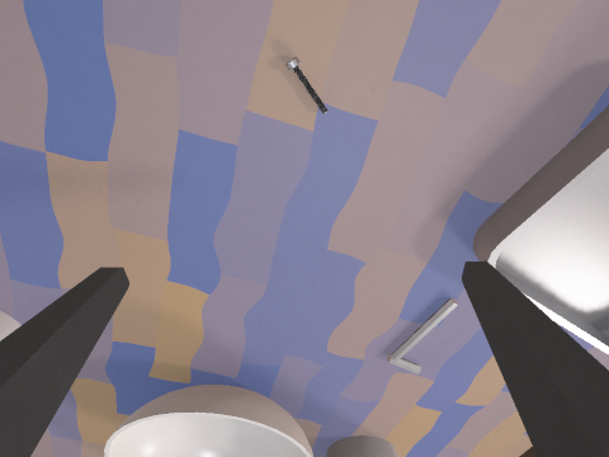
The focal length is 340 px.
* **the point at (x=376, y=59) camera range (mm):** 140
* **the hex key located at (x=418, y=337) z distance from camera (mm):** 219
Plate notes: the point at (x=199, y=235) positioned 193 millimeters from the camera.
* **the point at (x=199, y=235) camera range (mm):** 193
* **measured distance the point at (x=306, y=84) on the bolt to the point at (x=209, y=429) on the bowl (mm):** 286
